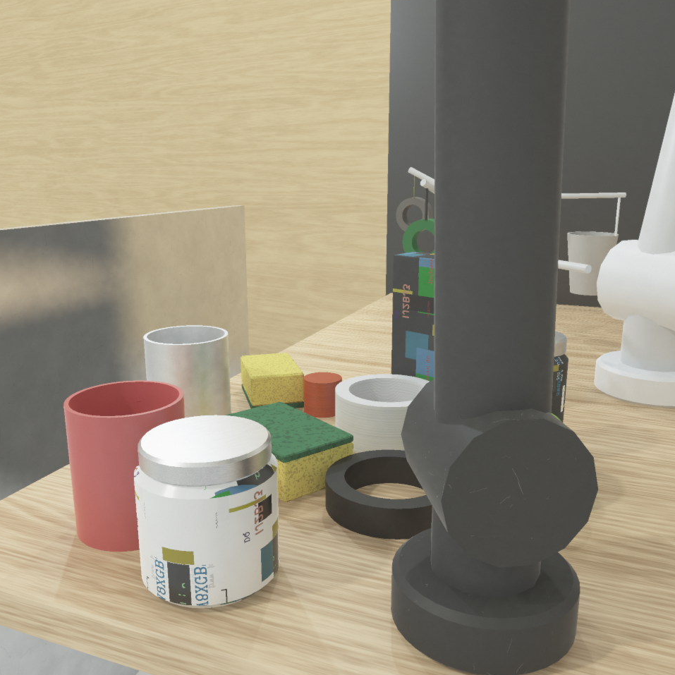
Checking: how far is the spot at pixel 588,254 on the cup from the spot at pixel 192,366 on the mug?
Roughly 63 cm.
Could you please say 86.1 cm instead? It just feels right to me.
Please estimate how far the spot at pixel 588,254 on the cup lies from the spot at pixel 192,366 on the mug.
Roughly 63 cm.
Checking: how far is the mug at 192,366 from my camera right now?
Roughly 66.2 cm.
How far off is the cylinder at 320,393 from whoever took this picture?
Roughly 72.5 cm.
